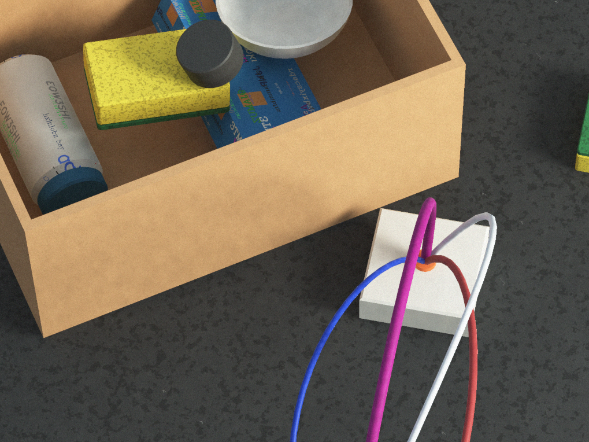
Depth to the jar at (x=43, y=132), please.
About 8ft.

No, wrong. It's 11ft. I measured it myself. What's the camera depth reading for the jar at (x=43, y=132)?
11ft.

